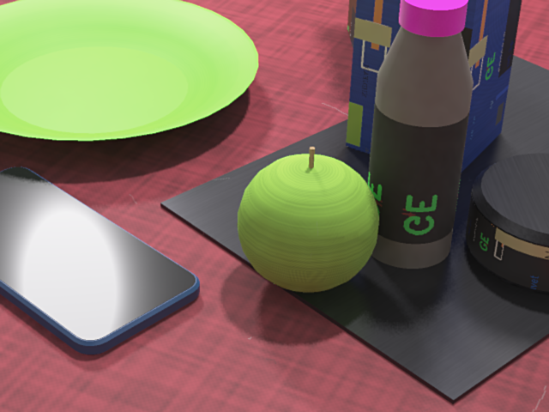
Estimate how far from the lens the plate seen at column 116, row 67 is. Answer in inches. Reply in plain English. The distance between the lens and the plate seen at column 116, row 67 is 29.8 in.
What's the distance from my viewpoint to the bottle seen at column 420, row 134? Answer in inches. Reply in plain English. Seen from the camera, the bottle seen at column 420, row 134 lies at a depth of 21.4 in.
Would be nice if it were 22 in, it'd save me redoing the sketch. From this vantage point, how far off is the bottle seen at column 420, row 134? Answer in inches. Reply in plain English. The bottle seen at column 420, row 134 is at a depth of 21.4 in.
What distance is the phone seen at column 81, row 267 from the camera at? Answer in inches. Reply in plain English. The phone seen at column 81, row 267 sits 22.4 in from the camera.
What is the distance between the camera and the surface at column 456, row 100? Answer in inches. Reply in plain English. Along the camera's viewing axis, the surface at column 456, row 100 is 21.2 in out.
